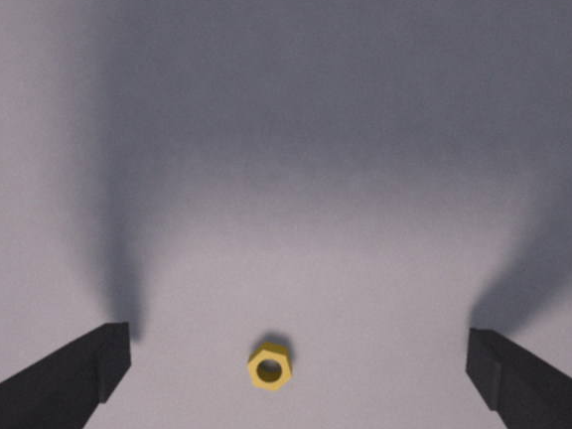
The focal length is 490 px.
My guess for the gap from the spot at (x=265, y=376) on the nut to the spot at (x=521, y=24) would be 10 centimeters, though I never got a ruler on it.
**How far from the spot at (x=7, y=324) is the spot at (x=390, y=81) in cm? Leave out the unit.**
14.6

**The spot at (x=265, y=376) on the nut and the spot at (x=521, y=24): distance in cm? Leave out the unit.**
13.3

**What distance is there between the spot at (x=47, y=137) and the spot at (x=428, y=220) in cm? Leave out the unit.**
12.1

